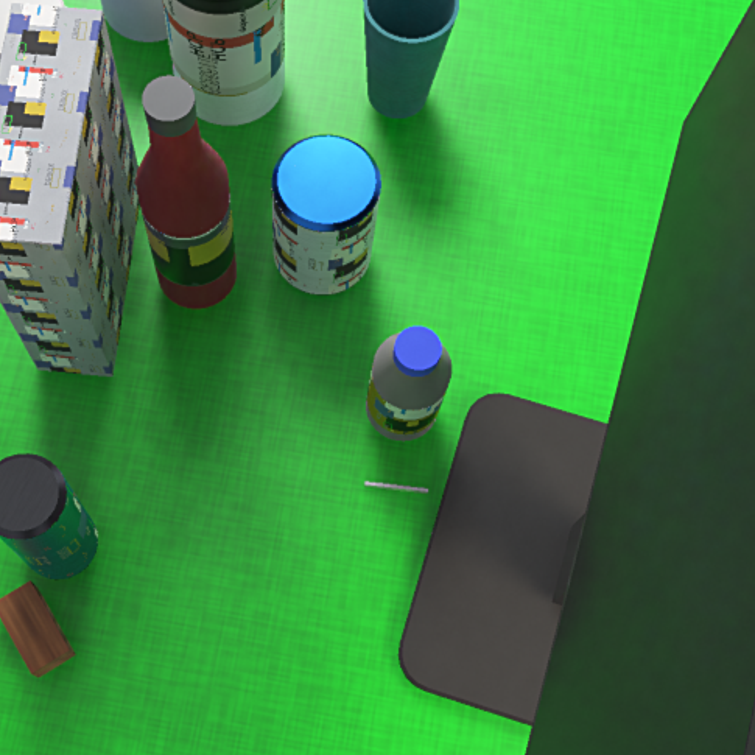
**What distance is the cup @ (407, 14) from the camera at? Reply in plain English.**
Its depth is about 90.2 cm.

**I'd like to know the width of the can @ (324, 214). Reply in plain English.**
Around 6.9 cm, I'd say.

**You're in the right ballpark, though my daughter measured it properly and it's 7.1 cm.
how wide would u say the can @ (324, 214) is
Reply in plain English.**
According to the information above, 7.1 cm.

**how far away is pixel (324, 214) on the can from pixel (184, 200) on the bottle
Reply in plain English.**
It comes to 10.4 cm.

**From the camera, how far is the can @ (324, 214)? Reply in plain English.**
The camera is 82.2 cm from the can @ (324, 214).

